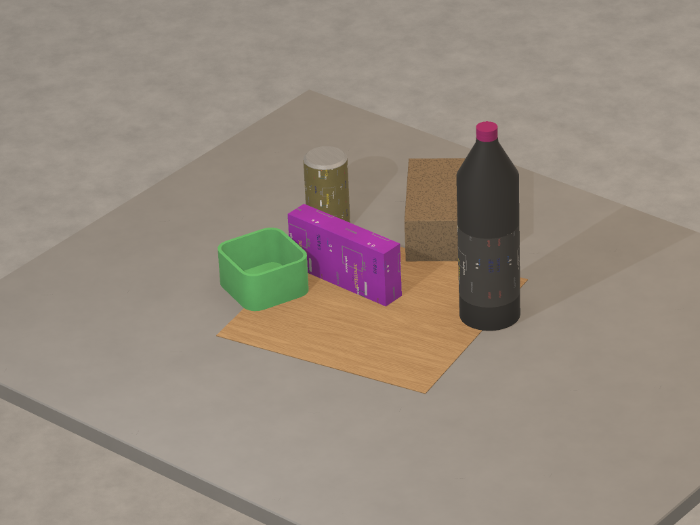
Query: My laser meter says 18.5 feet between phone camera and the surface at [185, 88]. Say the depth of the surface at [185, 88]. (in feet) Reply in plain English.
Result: The camera sees the surface at [185, 88] at a depth of 18.5 feet.
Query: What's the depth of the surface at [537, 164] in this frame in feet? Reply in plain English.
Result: Relative to the camera, the surface at [537, 164] sits at a depth of 17.6 feet.
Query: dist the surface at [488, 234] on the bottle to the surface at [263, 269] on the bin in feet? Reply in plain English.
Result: The vector from the surface at [488, 234] on the bottle to the surface at [263, 269] on the bin has a length of 1.2 feet.
